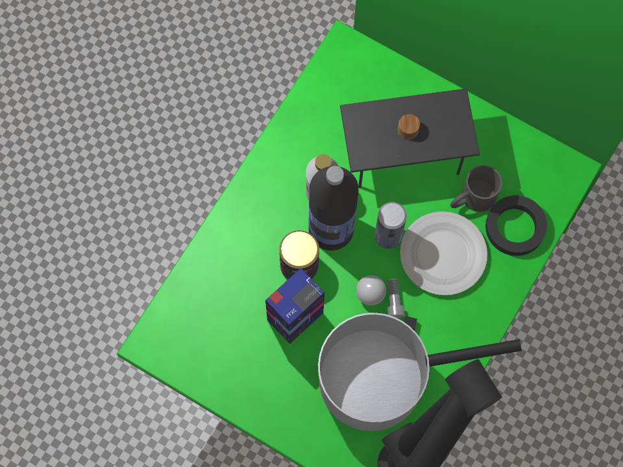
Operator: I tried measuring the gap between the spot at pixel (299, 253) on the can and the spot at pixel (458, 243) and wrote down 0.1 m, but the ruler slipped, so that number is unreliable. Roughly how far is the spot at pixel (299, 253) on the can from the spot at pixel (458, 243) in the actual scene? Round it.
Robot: 0.3 m
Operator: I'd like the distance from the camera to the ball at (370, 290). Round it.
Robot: 2.5 m
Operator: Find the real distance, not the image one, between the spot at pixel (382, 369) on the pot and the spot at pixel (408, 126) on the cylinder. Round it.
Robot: 0.5 m
